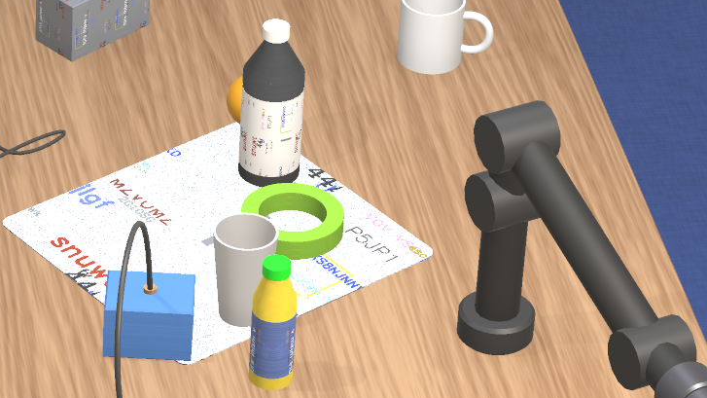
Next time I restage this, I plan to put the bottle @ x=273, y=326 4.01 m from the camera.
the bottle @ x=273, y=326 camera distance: 4.69 m
